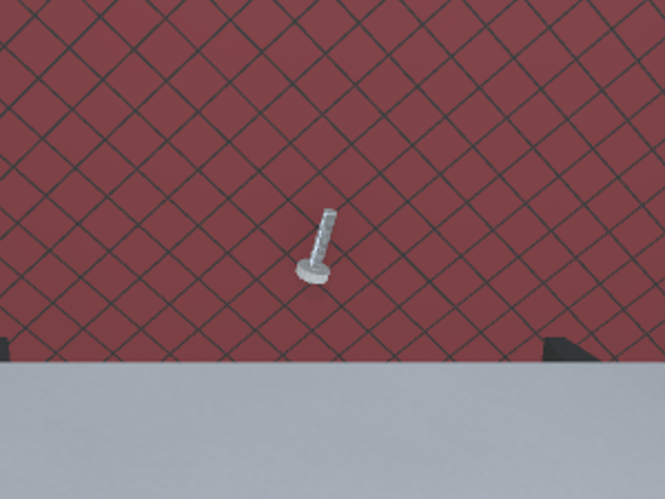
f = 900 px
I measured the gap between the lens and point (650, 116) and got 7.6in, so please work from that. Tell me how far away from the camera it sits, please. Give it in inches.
7.6in.
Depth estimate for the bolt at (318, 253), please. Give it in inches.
7.7in.
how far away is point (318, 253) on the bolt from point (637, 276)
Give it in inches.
2.9in.
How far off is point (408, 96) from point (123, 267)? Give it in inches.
2.9in.
